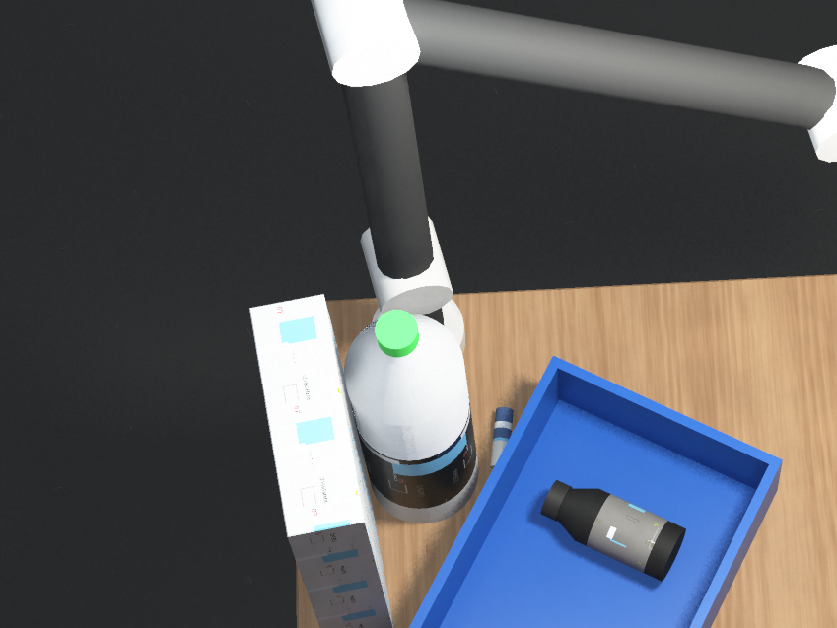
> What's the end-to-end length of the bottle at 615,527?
Around 0.11 metres
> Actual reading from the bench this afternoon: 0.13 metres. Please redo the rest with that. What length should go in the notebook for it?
0.13 metres
